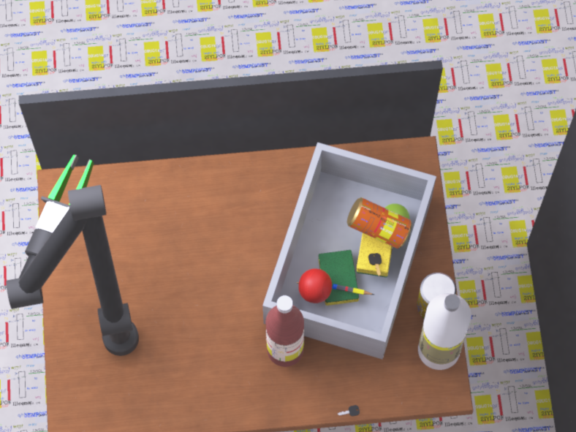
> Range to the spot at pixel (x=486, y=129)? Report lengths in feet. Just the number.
15
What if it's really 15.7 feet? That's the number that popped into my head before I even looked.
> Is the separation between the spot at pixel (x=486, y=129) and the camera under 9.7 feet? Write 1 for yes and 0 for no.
0
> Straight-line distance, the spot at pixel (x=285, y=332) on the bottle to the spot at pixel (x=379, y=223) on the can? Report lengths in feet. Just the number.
1.1
